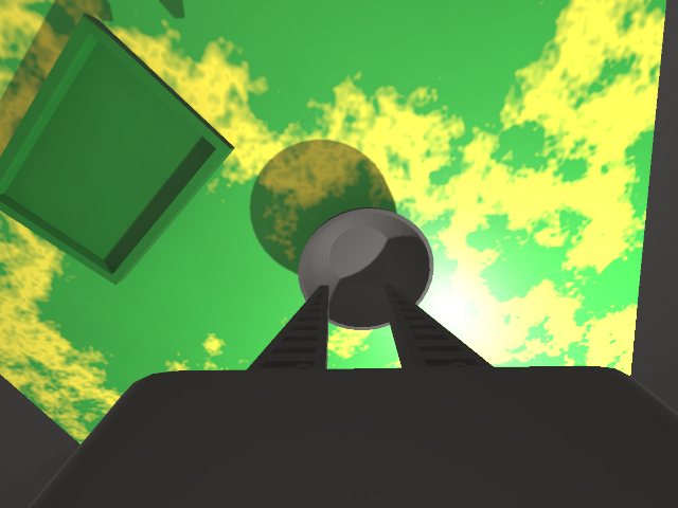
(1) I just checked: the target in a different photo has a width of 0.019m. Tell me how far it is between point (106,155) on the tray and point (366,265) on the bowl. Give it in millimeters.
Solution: 204mm.
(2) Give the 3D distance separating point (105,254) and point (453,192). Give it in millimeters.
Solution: 279mm.
